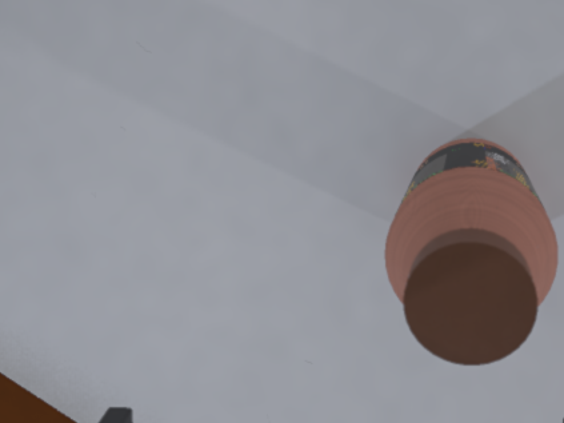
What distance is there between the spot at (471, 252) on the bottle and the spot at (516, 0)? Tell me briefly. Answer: They're about 141 mm apart.
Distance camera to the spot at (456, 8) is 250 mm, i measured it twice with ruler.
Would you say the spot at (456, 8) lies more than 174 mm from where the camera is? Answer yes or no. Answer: Yes.
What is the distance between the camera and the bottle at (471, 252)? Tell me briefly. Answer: 143 mm.
